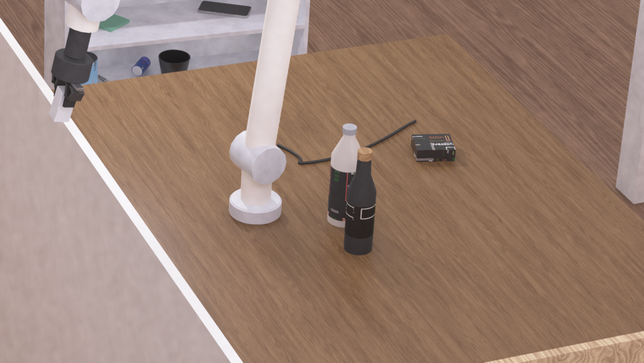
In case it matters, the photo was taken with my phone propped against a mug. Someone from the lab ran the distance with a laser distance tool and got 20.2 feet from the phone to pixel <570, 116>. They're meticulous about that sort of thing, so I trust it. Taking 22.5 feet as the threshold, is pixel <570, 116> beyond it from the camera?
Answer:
no
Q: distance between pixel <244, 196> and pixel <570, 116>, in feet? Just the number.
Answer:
6.8
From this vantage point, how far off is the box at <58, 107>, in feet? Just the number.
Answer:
12.9
